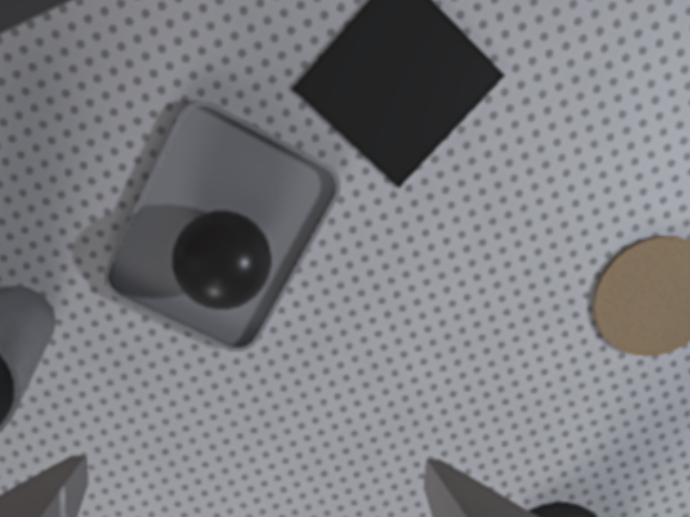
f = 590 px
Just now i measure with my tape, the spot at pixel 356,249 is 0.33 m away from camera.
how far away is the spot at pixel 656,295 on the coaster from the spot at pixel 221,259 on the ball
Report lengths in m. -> It comes to 0.25 m.
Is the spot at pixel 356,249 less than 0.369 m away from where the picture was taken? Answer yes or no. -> Yes
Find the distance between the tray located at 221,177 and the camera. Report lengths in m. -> That's 0.305 m.
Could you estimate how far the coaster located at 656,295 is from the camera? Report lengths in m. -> That's 0.363 m.
